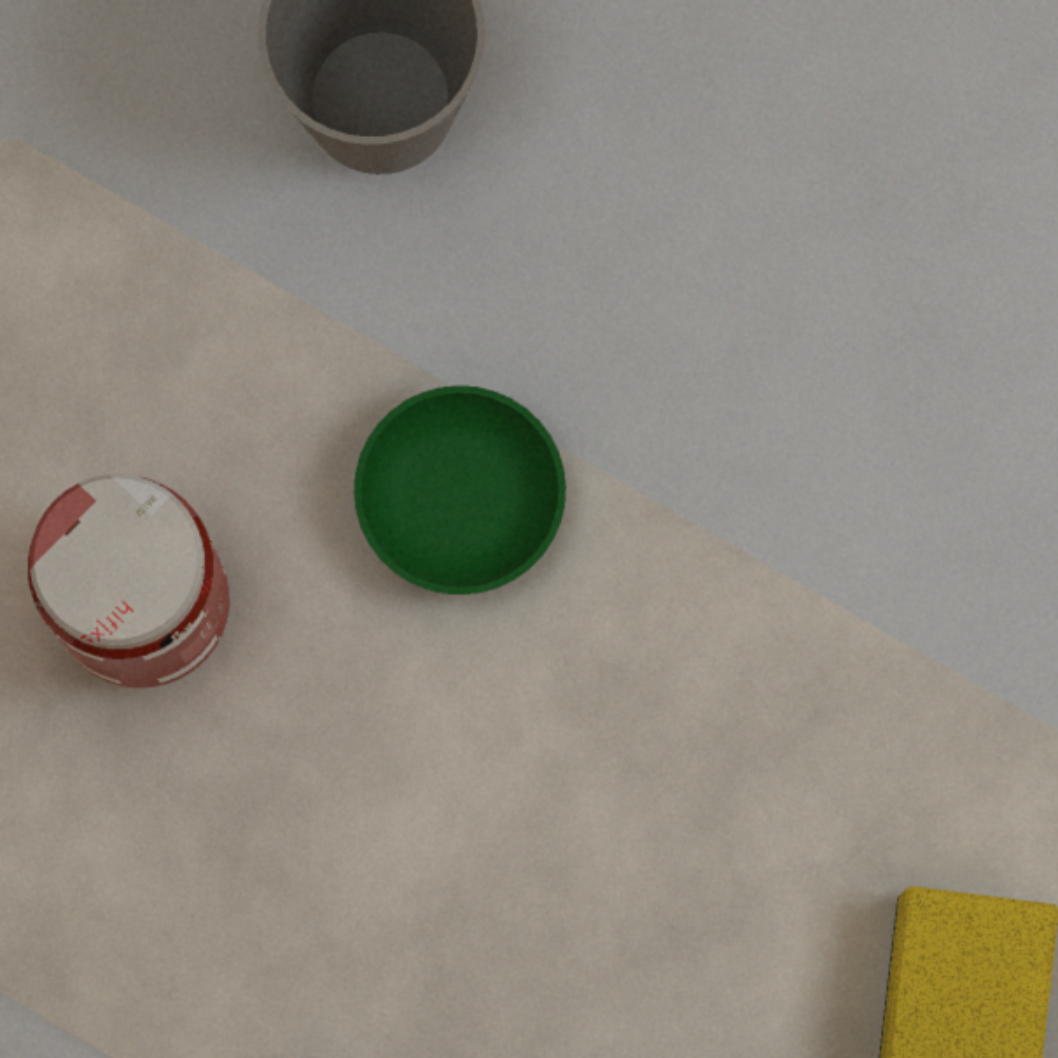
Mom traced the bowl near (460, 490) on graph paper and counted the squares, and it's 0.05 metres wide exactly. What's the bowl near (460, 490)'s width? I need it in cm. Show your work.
Real size ≈ 5.0 cm (given)
There's nothing to calculate: the width is 5.0 cm.
